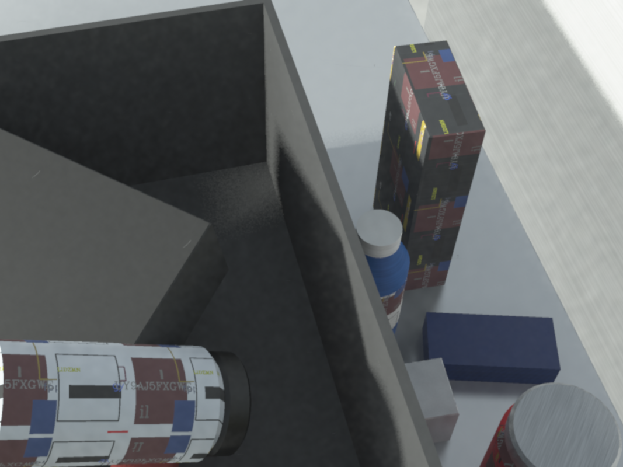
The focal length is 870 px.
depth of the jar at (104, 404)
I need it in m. Approx. 0.407 m.
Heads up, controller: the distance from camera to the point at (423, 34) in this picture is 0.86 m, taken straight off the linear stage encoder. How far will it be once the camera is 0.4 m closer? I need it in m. 0.46 m.
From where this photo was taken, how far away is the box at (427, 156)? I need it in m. Approx. 0.551 m.
